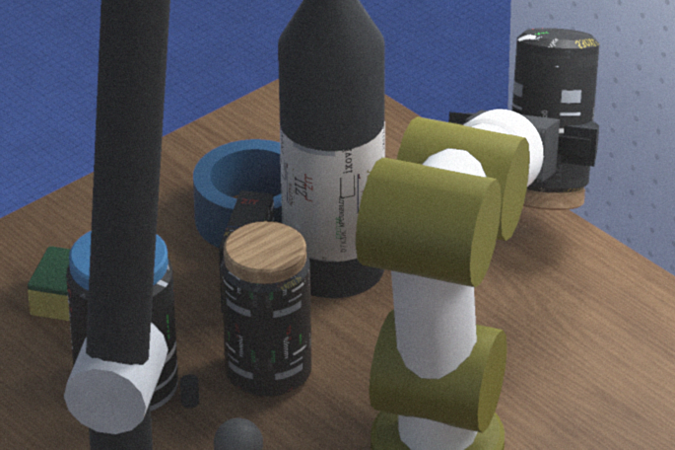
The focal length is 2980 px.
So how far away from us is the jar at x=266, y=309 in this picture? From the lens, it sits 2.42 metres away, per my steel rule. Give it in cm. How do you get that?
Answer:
Distance from the camera ≈ 242.0 cm (your figure)
No estimate is needed, so the answer is 242.0 cm.
